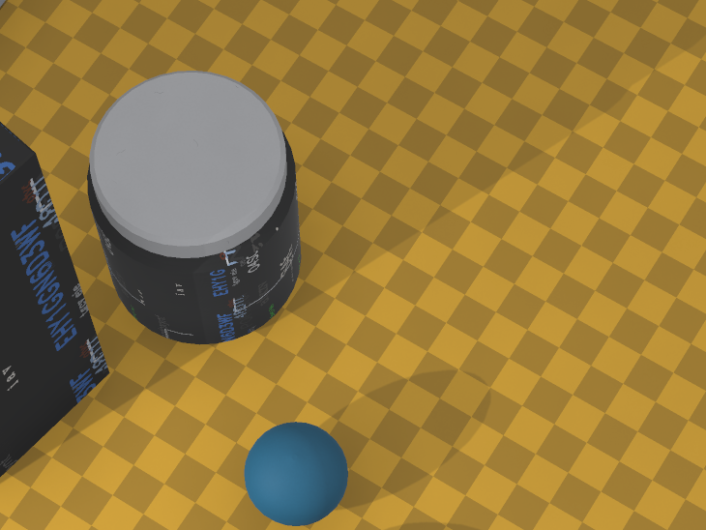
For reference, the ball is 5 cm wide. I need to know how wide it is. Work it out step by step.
Real size = 5.0 cm (as stated)
So the width is 5.0 cm.
